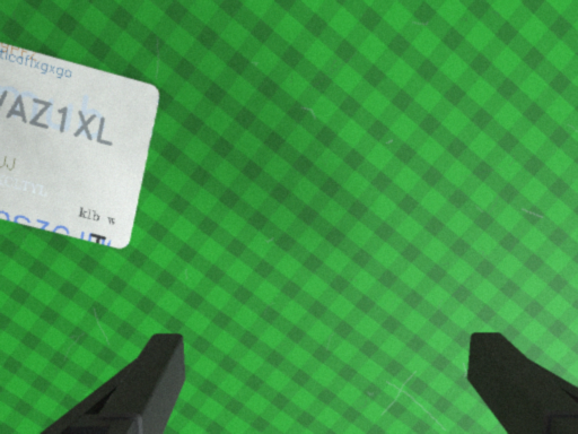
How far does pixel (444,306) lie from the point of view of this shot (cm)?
About 14.8 cm.
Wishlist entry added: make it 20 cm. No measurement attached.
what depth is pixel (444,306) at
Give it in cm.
About 14.8 cm.
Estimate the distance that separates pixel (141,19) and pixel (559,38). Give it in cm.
About 12.9 cm.
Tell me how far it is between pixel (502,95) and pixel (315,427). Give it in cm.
About 13.1 cm.
